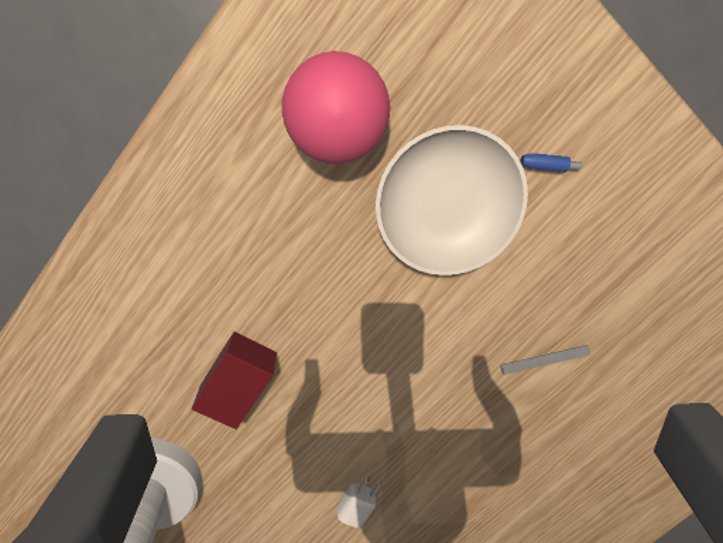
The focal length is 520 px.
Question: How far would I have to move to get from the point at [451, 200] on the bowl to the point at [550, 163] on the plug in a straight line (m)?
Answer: 0.073

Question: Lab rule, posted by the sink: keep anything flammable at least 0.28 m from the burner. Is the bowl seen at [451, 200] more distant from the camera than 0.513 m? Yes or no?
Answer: no

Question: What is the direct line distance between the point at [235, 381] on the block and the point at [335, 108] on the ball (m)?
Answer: 0.217

